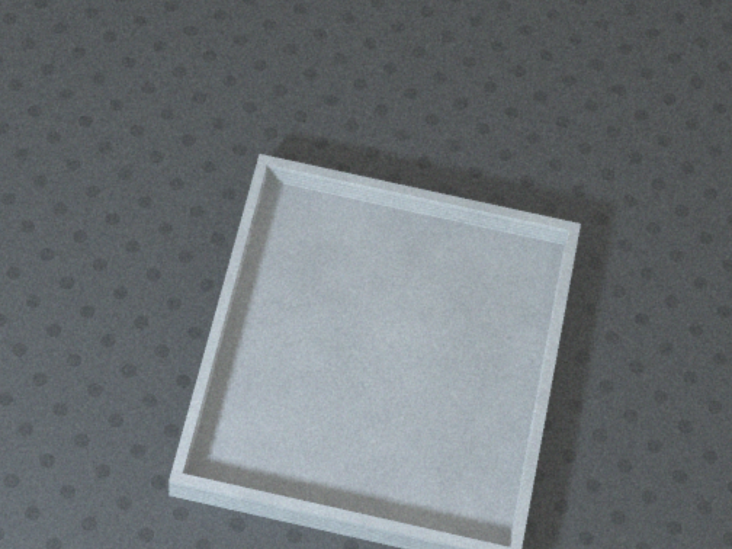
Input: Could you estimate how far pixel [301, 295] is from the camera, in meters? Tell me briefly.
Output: Its depth is about 1.25 meters.
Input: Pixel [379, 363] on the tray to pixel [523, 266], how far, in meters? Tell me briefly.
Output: My estimate is 0.11 meters.
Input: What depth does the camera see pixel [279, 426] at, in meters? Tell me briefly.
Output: About 1.21 meters.
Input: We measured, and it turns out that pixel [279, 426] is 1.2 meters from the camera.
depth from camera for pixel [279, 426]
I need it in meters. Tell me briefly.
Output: The stated value is 1.2 meters.
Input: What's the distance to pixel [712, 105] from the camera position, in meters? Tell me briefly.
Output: That's 1.34 meters.
